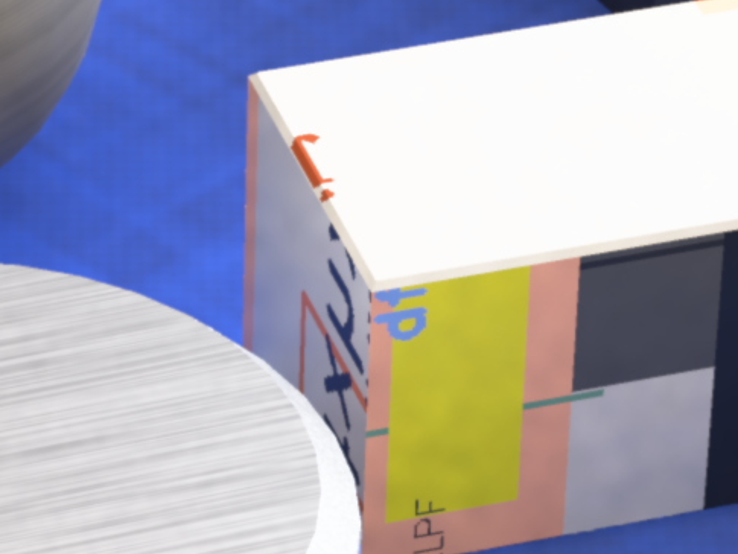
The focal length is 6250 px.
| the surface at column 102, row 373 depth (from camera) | 64.1 centimeters |
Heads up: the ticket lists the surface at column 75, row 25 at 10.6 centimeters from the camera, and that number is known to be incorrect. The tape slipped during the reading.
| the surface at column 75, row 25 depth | 69.9 centimeters |
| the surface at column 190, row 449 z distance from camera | 63 centimeters |
